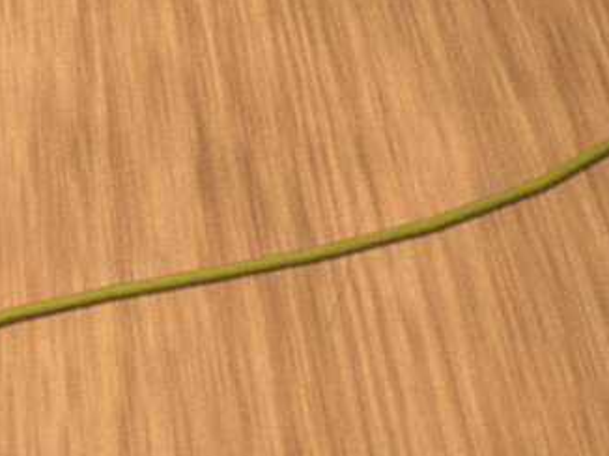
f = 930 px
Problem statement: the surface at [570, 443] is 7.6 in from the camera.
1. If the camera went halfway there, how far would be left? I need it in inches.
3.8 in
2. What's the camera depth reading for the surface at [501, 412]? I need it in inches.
7.7 in
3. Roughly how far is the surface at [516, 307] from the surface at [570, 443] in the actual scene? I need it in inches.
1.2 in
